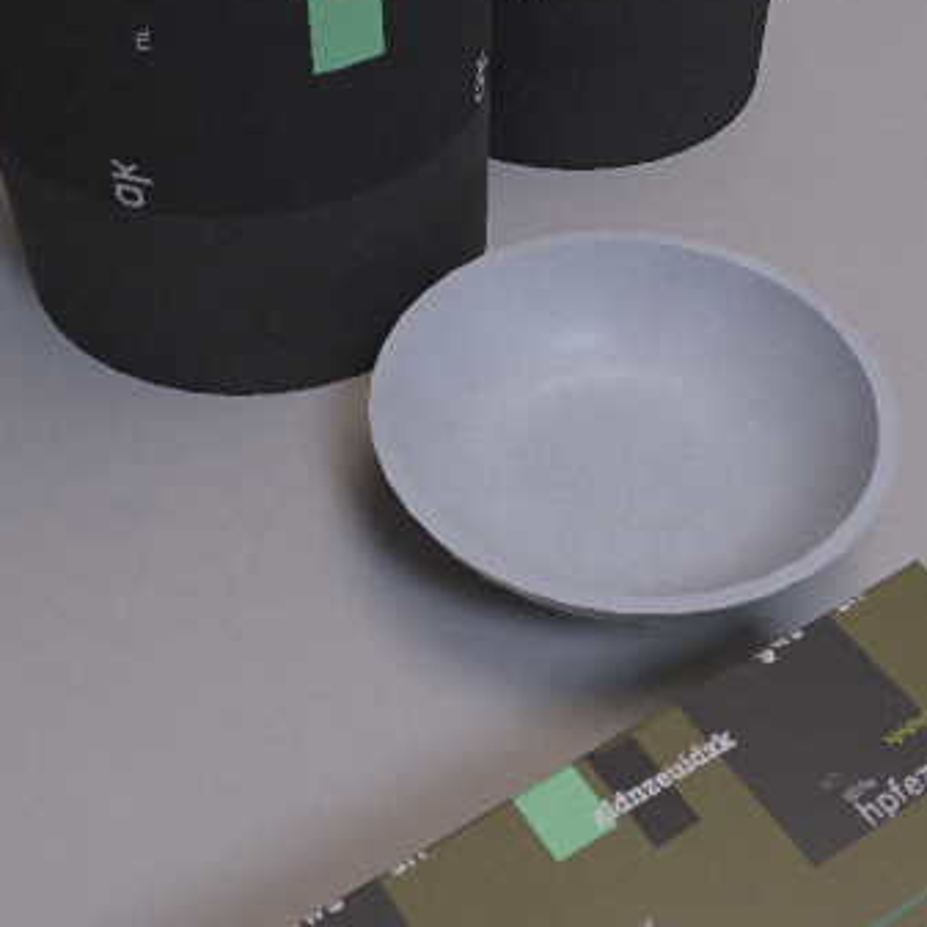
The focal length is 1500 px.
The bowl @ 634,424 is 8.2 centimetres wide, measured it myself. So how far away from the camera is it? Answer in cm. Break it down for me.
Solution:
Real span = 8.2 cm (given)
Edges: (372, 426), (898, 426)
Span in the image = 898 − 372 = 526 px
Depth = focal length × real span ÷ span in the image = 1500 × 8.2 ÷ 526 = 23.4 cm
